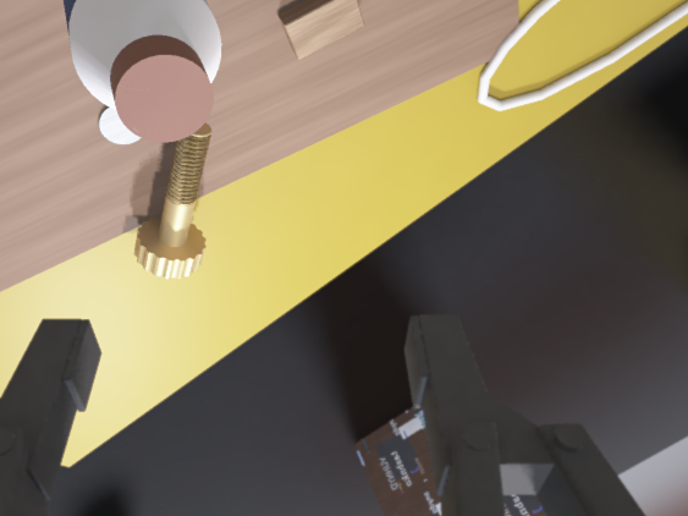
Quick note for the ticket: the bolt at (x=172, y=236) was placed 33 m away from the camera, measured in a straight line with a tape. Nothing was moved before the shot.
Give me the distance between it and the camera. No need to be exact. About 33 centimetres, going by the photo. Is 33 m a typo?
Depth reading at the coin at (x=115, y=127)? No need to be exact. 30 centimetres
